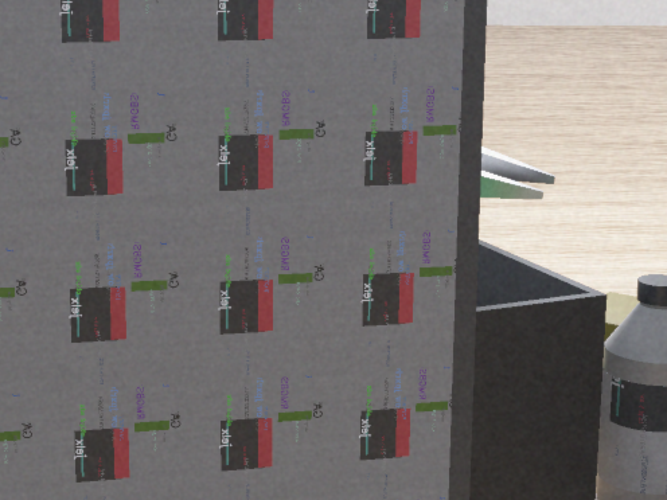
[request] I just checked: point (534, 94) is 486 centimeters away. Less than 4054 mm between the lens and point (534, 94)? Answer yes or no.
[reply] No.
